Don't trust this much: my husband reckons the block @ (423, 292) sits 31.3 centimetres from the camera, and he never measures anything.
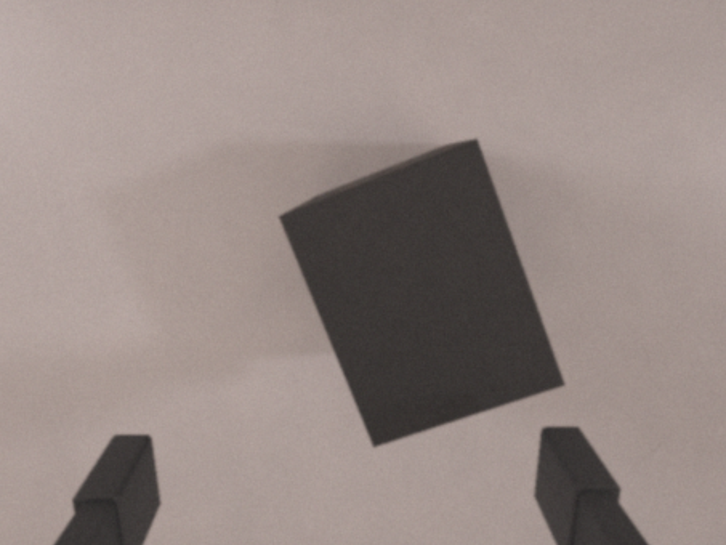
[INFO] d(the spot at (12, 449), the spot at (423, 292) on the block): 23.6 centimetres
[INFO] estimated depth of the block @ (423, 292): 15.5 centimetres
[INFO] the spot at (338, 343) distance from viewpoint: 15.9 centimetres
